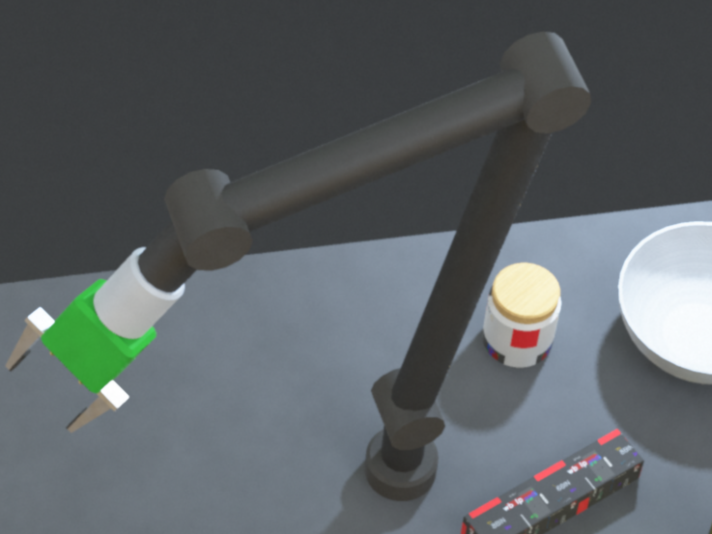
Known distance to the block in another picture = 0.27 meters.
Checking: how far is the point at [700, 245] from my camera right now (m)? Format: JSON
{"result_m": 2.32}

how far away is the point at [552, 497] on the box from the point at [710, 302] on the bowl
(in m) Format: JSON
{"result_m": 0.32}

